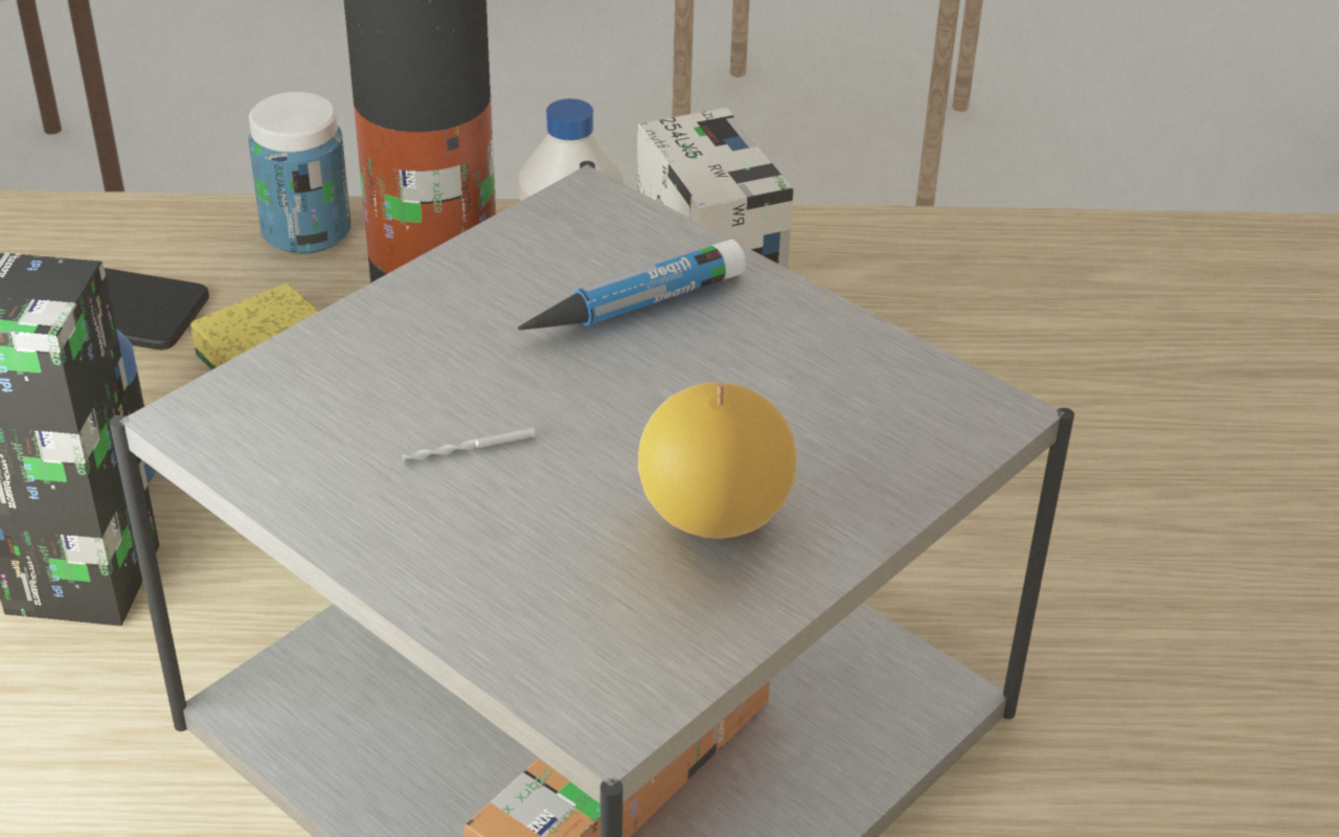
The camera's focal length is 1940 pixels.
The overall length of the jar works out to 4.4 inches.
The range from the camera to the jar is 52.2 inches.
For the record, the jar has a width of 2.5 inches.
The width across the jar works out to 2.5 inches.
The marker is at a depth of 38.3 inches.
